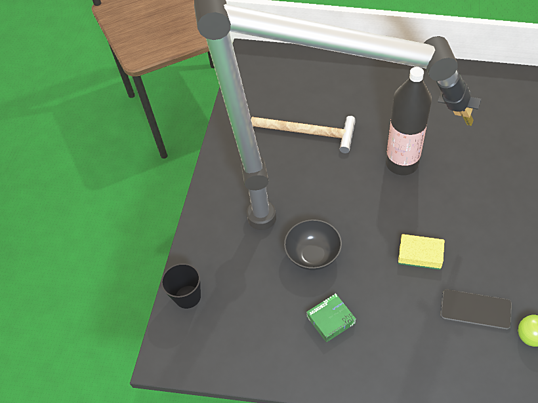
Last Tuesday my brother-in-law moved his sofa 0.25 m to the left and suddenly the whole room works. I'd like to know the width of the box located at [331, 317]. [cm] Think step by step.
Depth ~ 135.7 cm
Edge pixels: (315, 327), (346, 307)
Size in pixels = sqrt((346 - 315)**2 + (327 - 307)**2) = 37 px
Focal length ~ 620 px
True size = depth * size in pixels / focal length = 135.7 * 37 / 620 = 8.1 cm
